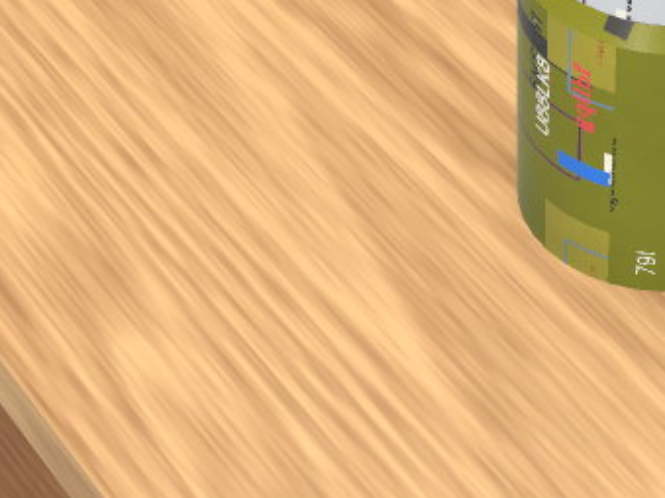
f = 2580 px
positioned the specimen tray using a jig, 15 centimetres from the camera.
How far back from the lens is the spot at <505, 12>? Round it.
84 centimetres
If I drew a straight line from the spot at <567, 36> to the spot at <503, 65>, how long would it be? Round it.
13 centimetres
